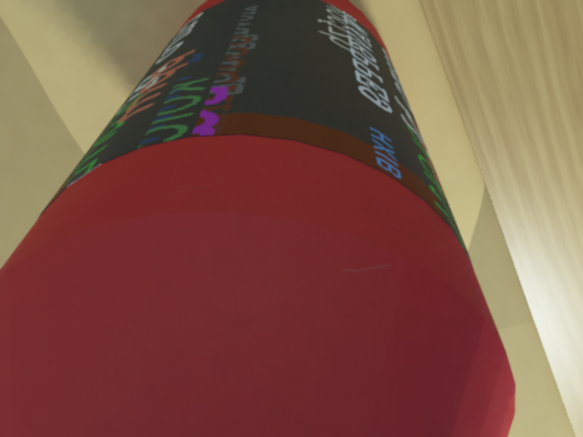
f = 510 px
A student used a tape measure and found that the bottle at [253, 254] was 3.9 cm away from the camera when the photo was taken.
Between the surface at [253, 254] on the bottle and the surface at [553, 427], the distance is 22.7 cm.
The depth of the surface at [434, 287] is 4.3 cm.
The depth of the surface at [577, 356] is 18.8 cm.
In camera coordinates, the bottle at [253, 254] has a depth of 3.9 cm.
